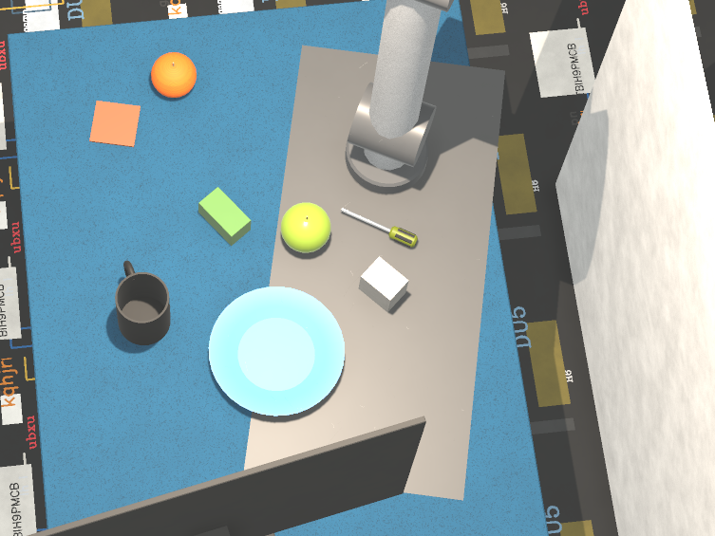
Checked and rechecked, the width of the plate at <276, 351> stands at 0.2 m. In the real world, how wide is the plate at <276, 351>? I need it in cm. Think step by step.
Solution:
True span ≈ 20.0 cm (as stated)
No estimate is needed, so the answer is 20.0 cm.
